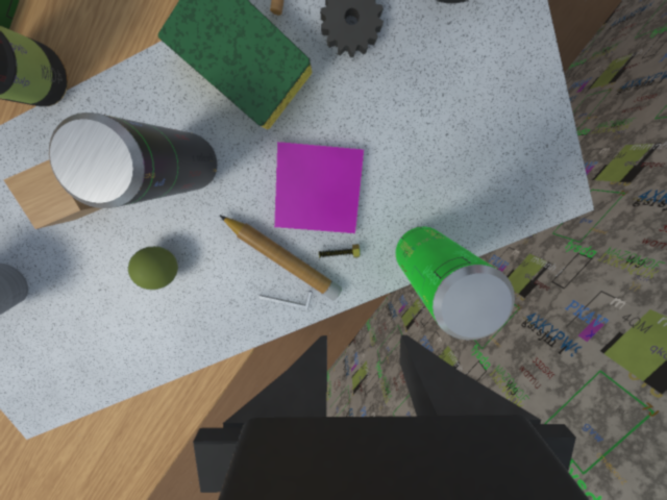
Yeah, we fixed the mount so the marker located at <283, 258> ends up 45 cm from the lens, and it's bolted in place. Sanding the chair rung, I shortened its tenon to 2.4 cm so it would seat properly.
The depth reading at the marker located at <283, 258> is 45 cm.
